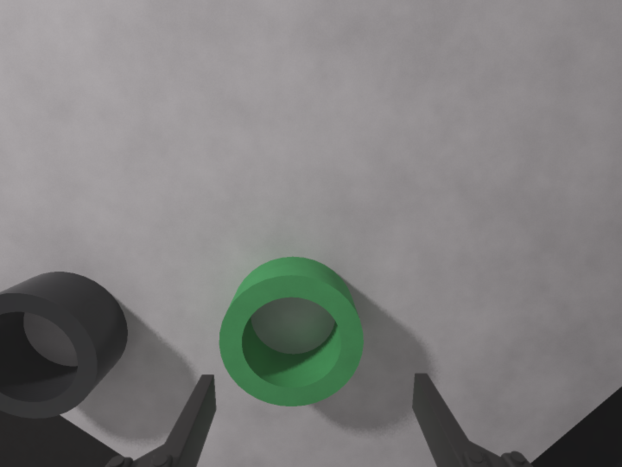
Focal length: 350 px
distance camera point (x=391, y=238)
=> 30.2 centimeters
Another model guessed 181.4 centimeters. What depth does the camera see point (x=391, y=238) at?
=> 30.2 centimeters
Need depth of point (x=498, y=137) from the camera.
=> 28.5 centimeters
